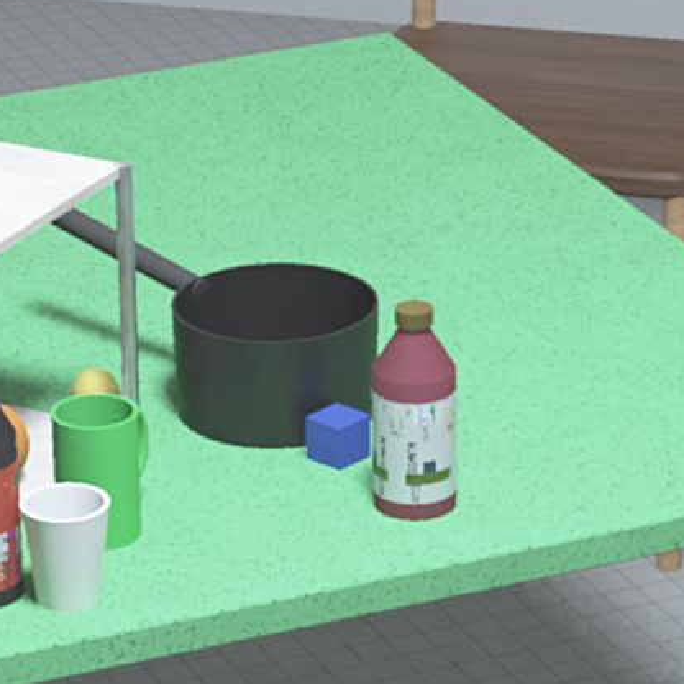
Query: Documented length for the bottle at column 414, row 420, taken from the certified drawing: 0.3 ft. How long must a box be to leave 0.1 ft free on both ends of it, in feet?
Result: Going by the figure you gave, it's 0.5 ft.
